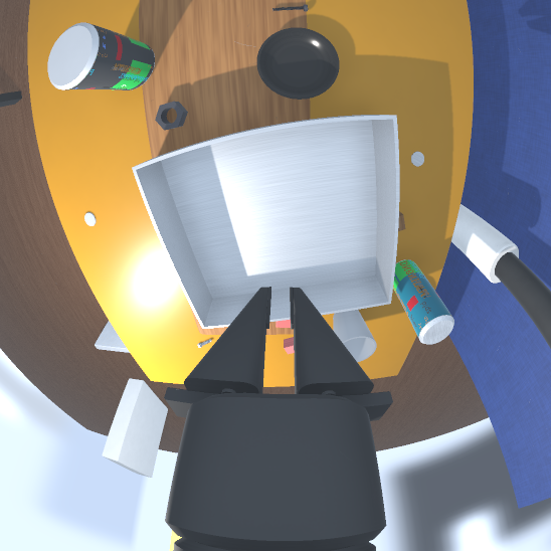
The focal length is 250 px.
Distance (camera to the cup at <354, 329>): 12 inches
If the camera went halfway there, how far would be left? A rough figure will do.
6 inches

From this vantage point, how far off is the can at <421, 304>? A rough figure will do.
roughly 9 inches

